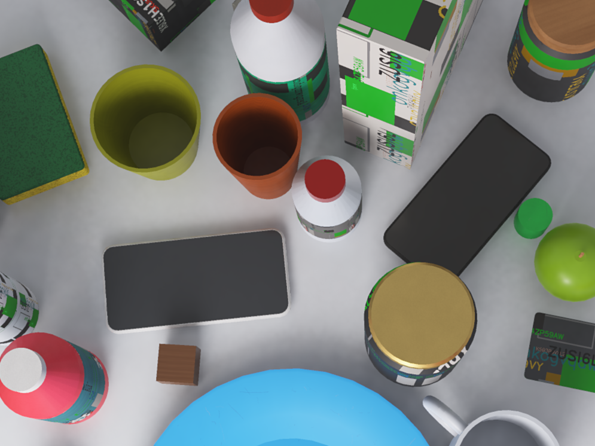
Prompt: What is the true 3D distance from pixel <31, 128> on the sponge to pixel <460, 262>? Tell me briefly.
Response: Straight line: 36.5 cm.

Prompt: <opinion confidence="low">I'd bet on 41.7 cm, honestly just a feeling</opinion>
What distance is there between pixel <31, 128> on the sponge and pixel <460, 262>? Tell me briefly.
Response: ~36.5 cm

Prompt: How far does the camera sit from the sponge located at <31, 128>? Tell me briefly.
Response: 105.5 cm.

